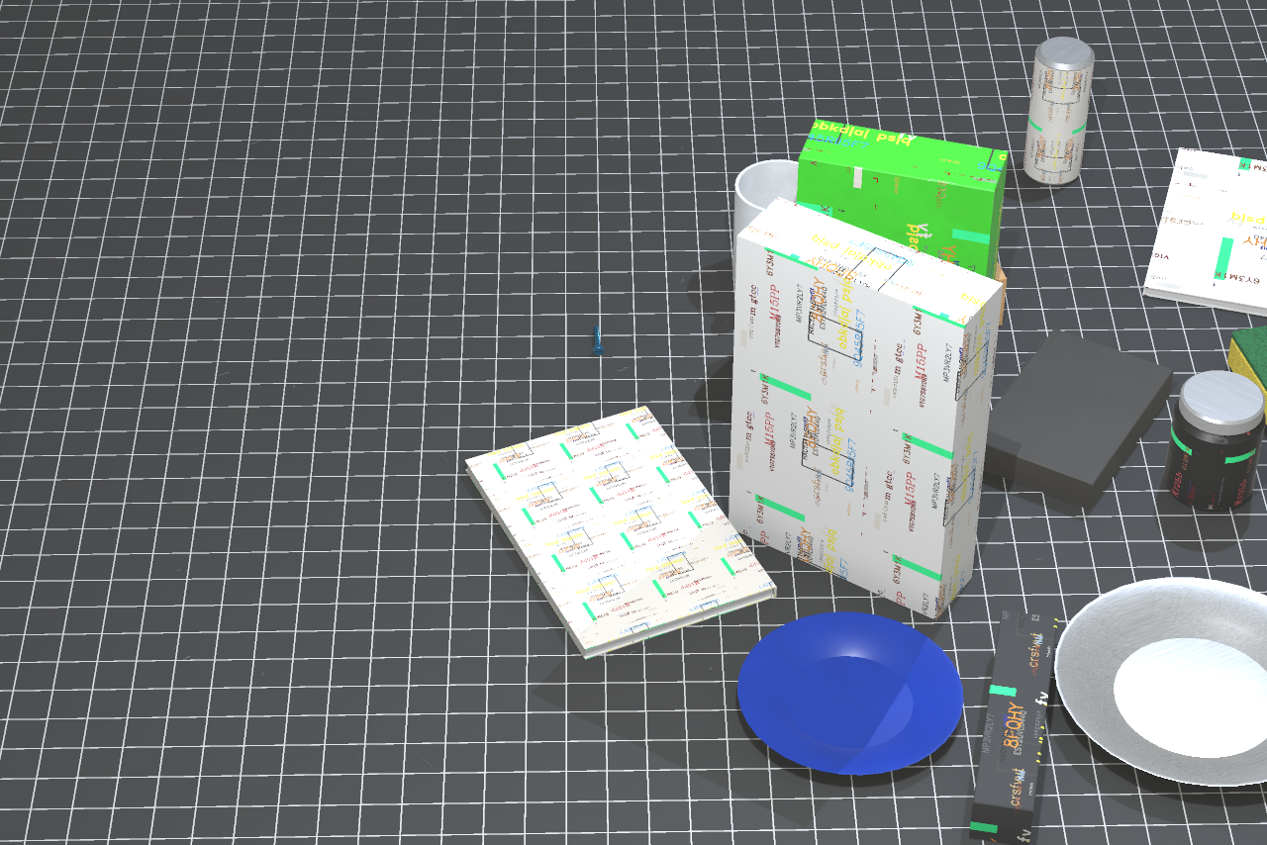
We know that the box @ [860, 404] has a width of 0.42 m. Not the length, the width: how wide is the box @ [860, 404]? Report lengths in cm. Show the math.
True size ≈ 42.0 cm (from the question)
No estimate is needed, so the answer is 42.0 cm.
